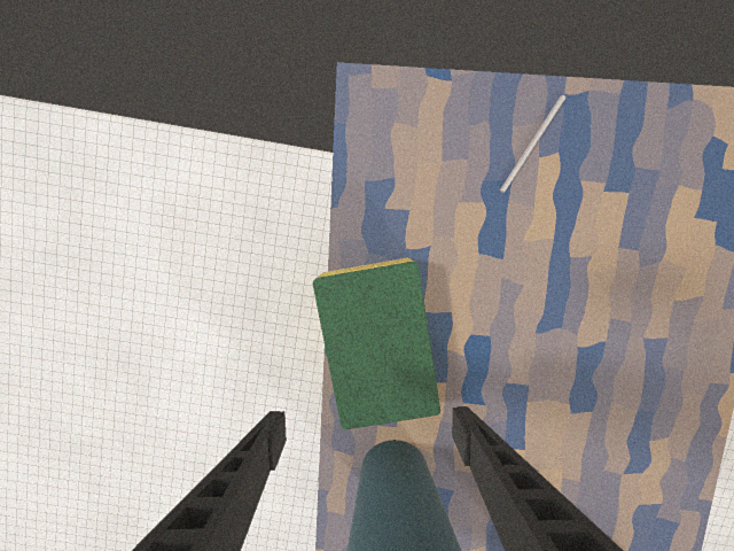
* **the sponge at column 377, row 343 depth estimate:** 20.5 centimeters
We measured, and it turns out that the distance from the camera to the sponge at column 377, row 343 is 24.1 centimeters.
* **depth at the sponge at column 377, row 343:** 24.1 centimeters
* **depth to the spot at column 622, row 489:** 30.1 centimeters
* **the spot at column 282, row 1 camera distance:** 125.6 centimeters
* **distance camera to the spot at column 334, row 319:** 23.9 centimeters
